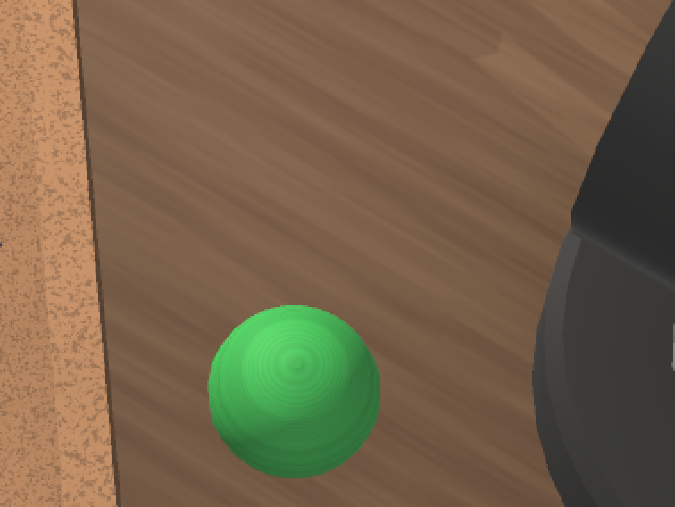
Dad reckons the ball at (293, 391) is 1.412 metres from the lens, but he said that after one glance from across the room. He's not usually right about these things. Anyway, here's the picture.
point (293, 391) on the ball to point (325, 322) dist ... 0.02 metres
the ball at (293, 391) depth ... 0.687 metres
